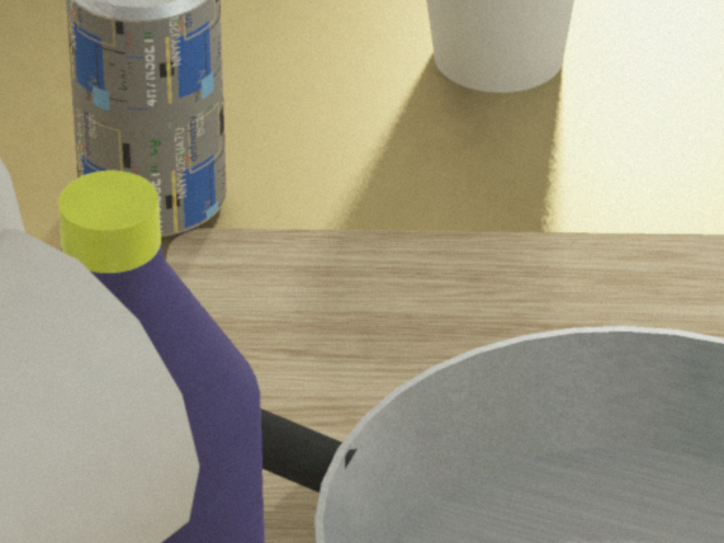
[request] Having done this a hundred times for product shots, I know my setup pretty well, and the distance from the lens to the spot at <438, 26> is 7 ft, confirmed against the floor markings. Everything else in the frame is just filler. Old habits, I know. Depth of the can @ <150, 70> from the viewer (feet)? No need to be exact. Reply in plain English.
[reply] 6 ft.
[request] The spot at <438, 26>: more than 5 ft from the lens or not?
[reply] yes
